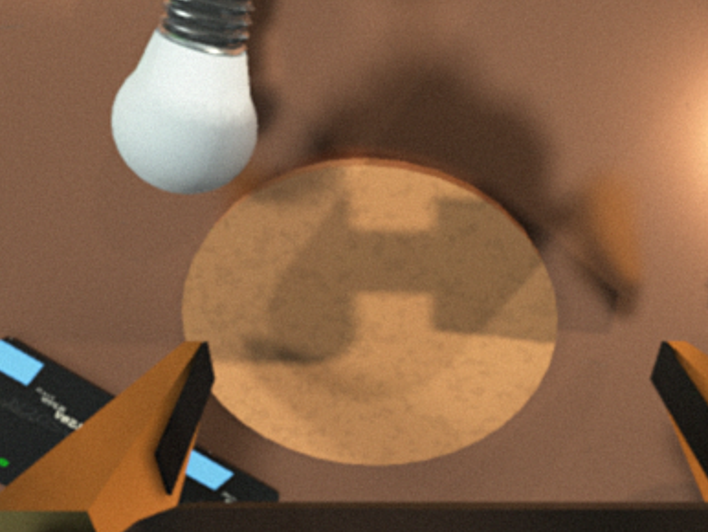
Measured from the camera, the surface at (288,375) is 13.5 cm away.
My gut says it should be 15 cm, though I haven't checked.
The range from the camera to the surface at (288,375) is 13.5 cm.
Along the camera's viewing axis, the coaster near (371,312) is 12.3 cm out.
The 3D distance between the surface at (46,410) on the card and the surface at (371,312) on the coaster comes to 9.4 cm.
